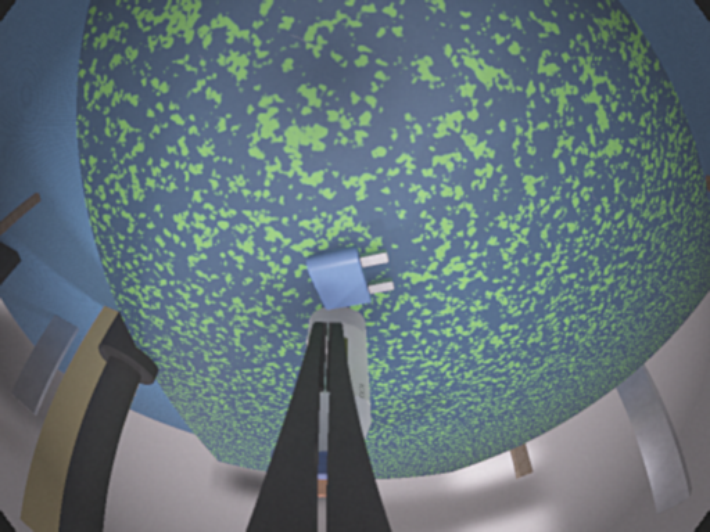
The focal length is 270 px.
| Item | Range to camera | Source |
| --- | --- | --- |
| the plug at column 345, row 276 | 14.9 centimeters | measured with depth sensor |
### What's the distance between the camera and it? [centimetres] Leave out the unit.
14.9

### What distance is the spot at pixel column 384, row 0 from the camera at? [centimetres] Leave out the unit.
7.2

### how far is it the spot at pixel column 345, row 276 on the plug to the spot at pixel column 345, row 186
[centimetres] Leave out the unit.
5

